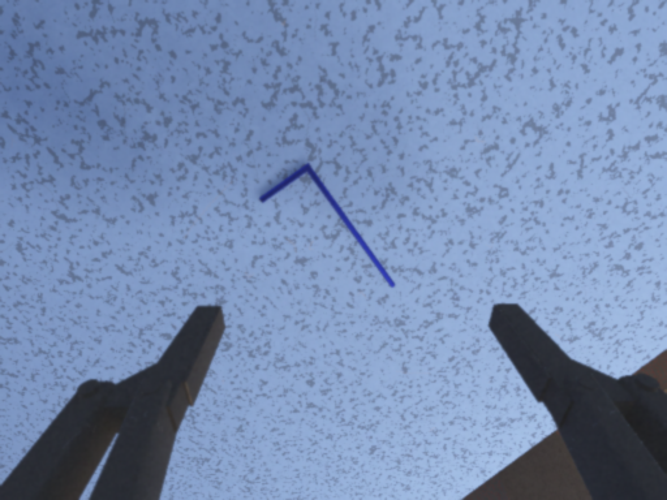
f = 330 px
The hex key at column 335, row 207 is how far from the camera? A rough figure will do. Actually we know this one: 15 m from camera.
That 15 m doesn't fit this picture. I'd estimate 15 cm.

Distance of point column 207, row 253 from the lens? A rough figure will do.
16 cm

